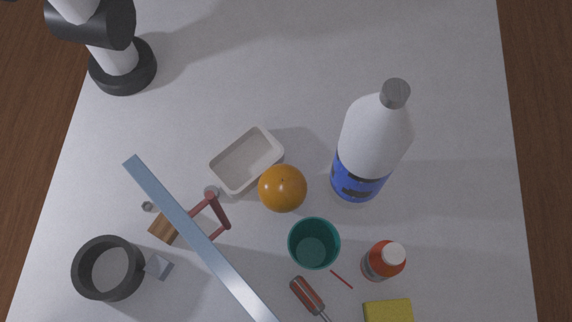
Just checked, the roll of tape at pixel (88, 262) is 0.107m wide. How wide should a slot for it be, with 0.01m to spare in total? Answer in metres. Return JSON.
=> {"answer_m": 0.117}
